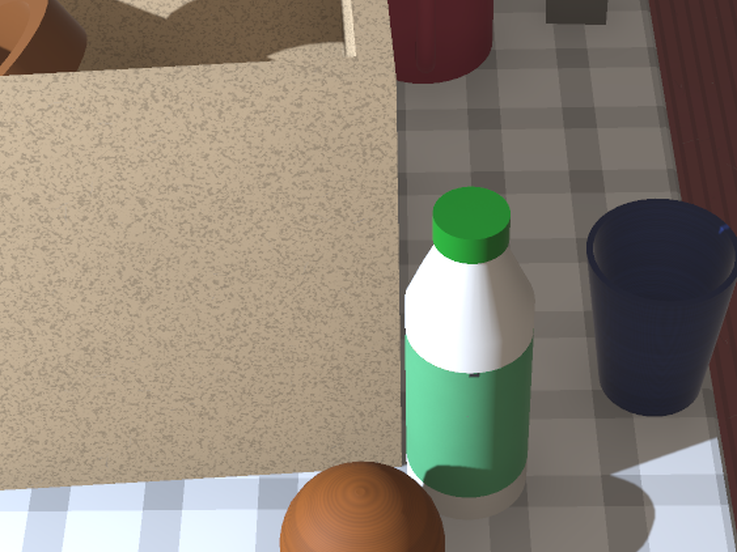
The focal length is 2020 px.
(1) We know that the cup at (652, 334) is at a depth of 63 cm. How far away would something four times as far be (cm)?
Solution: 252 cm.
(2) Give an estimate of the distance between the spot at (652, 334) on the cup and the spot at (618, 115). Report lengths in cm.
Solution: 16 cm.
